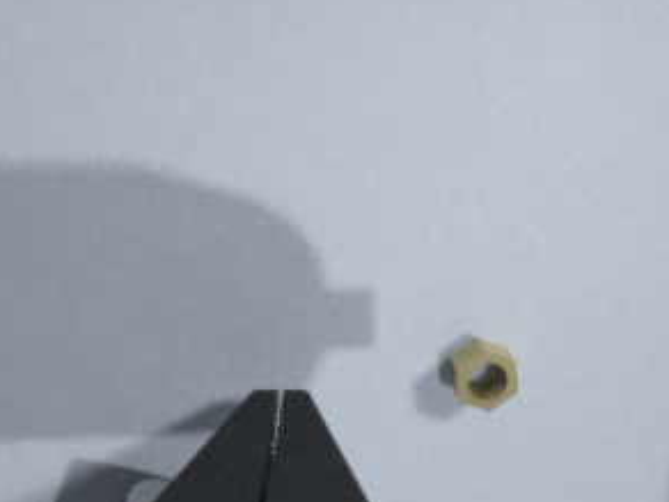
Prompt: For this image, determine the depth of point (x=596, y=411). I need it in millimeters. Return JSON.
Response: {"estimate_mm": 165}

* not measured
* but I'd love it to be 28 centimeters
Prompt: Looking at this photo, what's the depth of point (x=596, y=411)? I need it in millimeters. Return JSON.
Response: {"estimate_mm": 165}

